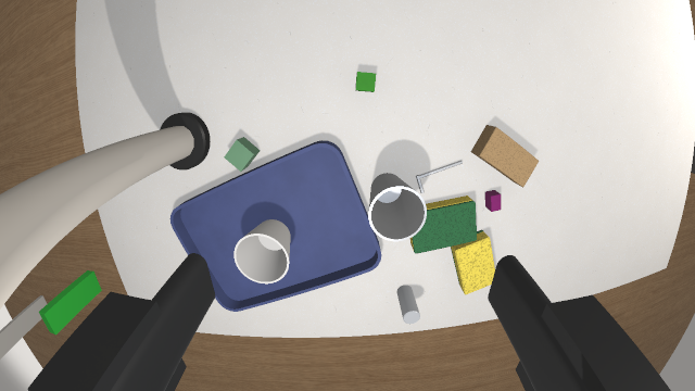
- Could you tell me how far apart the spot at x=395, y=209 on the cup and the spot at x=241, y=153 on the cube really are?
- Approx. 23.3 cm.
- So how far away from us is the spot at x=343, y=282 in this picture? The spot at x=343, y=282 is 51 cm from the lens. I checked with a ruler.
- 51 cm.
